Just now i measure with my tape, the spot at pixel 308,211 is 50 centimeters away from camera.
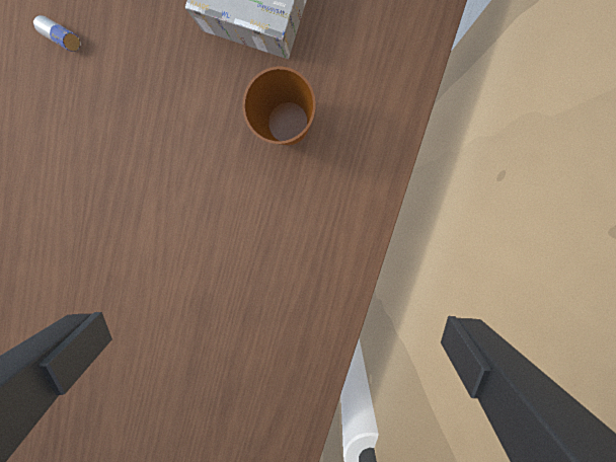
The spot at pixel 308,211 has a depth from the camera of 50 centimeters.
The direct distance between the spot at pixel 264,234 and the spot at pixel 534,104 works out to 43.3 centimeters.
